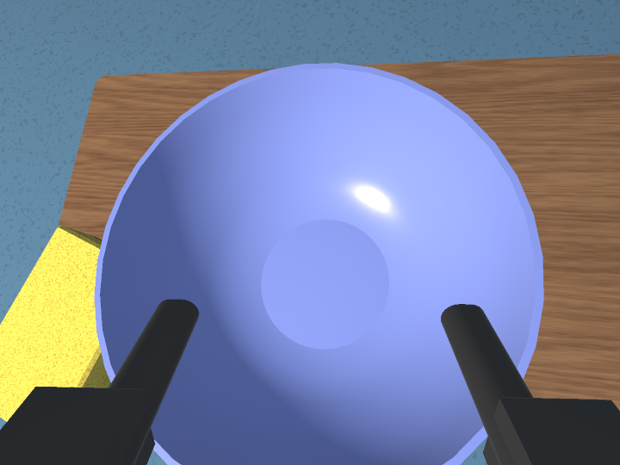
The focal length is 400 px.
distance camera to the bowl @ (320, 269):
23.8 centimetres
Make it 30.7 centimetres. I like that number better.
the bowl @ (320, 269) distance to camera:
23.8 centimetres
